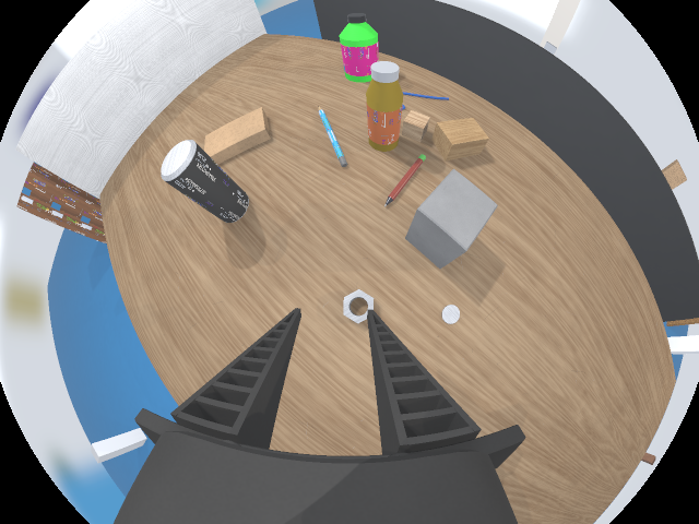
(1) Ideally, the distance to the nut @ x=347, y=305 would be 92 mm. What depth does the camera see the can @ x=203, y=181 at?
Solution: 203 mm
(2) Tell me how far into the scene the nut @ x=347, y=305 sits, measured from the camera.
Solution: 242 mm
